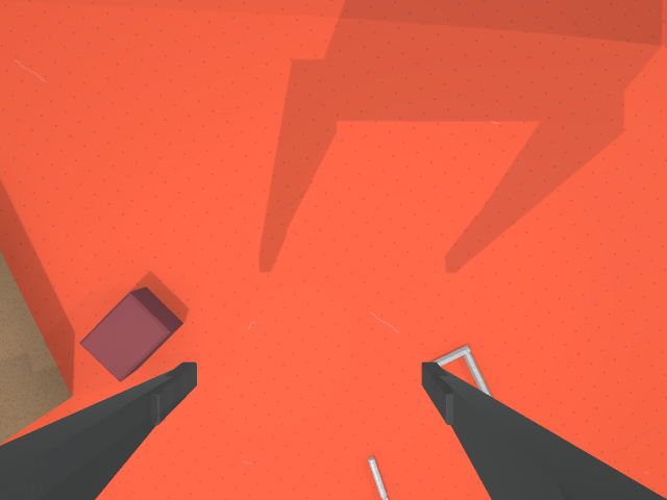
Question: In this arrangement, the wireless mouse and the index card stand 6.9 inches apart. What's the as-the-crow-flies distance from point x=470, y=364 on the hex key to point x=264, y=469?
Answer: 5.8 inches

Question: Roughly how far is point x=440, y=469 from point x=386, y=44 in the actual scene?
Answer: 10.4 inches

